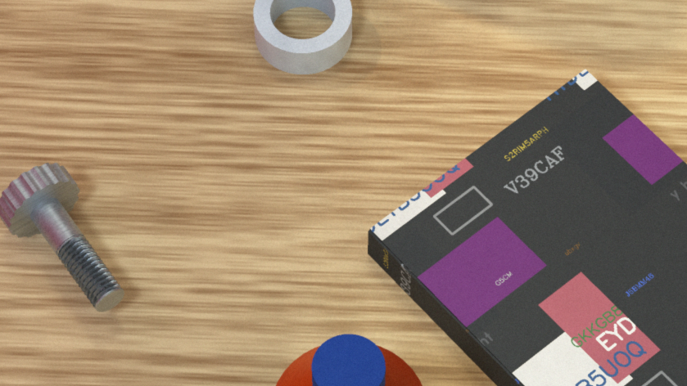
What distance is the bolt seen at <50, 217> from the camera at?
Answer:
1.27 meters
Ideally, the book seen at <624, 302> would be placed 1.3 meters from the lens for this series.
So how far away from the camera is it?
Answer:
1.25 meters
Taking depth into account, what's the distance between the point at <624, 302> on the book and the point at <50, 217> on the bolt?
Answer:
0.27 meters
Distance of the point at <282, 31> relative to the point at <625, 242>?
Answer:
0.21 meters
